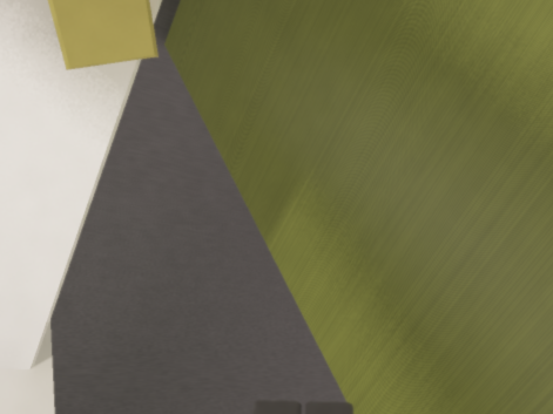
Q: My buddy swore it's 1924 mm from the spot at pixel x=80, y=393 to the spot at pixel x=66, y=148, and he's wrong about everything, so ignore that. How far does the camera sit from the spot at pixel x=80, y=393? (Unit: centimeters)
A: 147.1 cm.
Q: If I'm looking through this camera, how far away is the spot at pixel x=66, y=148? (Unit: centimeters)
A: 24 cm.
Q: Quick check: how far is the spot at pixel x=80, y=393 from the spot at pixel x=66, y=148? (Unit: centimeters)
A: 140.3 cm.
